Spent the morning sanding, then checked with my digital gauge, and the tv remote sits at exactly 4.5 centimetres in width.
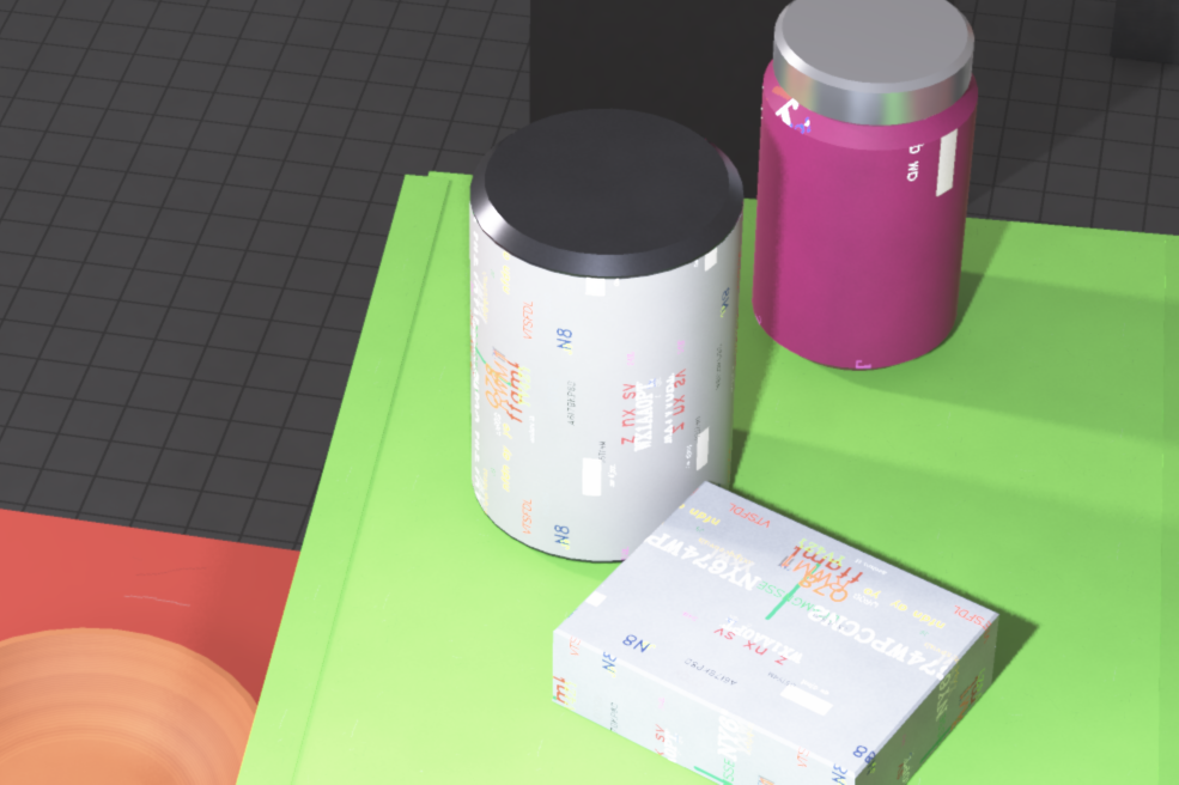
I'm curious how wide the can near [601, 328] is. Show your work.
Distance ≈ 102.3 cm
Edges: (471, 336), (736, 336)
Apparent size = 736 - 471 = 265 px
Focal length ≈ 3740 px
Real size = distance * apparent size / focal length = 102.3 * 265 / 3740 = 7.2 cm
